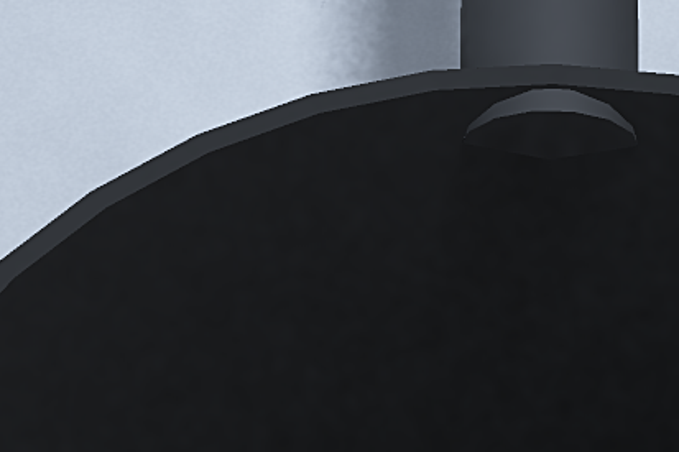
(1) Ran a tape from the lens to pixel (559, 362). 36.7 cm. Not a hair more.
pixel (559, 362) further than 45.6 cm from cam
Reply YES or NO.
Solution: NO
